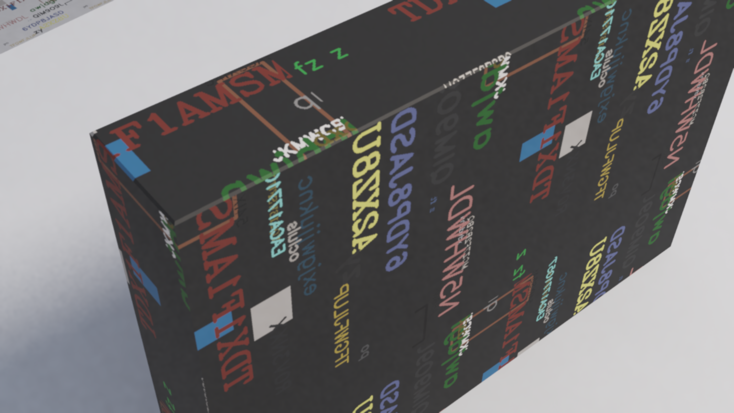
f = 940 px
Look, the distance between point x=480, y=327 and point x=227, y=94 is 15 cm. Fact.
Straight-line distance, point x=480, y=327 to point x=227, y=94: 15 cm.
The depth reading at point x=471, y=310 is 33.3 cm.
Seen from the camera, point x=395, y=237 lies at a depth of 27.2 cm.
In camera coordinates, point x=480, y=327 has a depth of 34.6 cm.
